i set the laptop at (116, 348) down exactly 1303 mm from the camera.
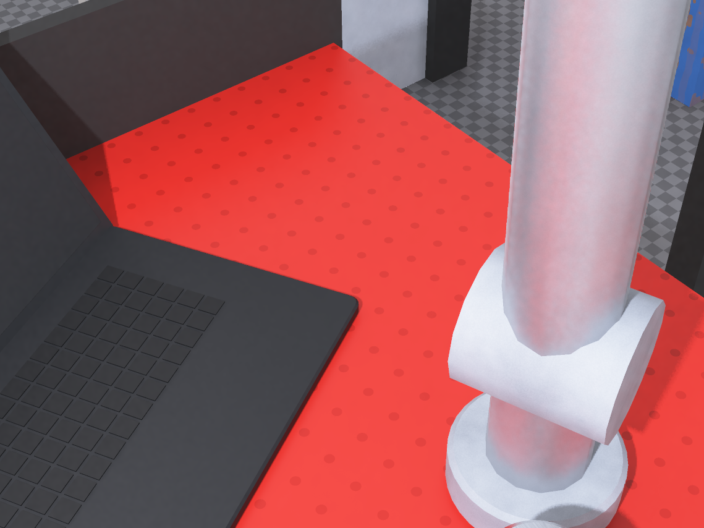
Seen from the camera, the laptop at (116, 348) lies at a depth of 1303 mm.
